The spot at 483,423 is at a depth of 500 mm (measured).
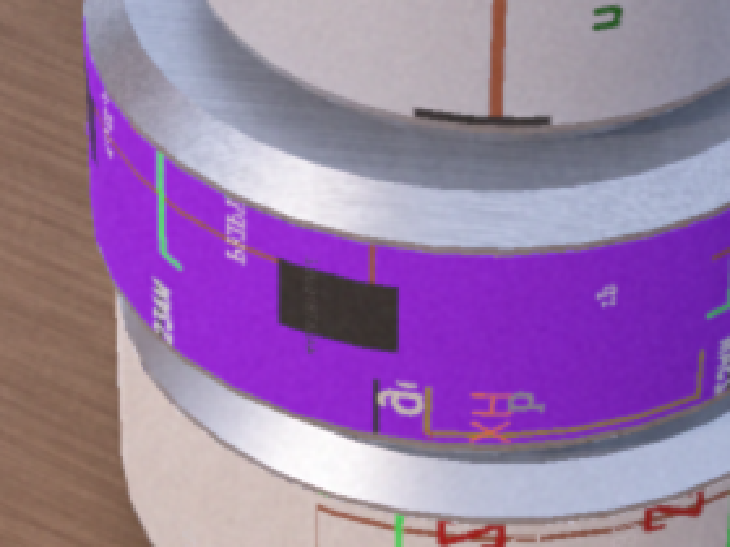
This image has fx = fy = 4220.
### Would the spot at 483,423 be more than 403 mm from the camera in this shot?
Yes.

